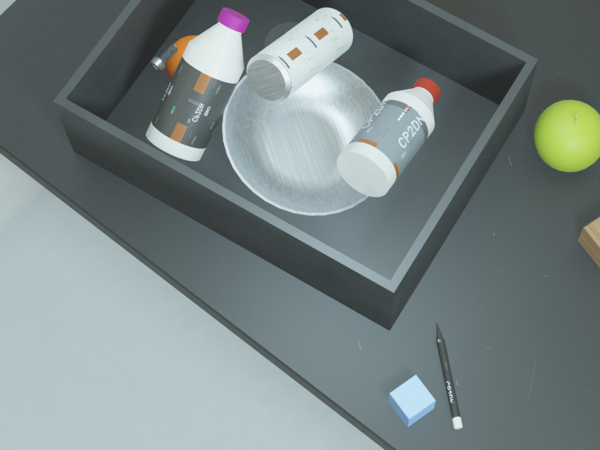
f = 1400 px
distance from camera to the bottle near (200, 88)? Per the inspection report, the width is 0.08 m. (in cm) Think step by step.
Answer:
Physical size = 8.0 cm (your figure)
Edge pixels: (176, 69), (230, 96)
Size in pixels = √((230 - 176)² + (96 - 69)²) = 60 px
Distance from the camera = focal length × physical size / size in pixels = 1400 × 8.0 / 60 = 186.7 cm
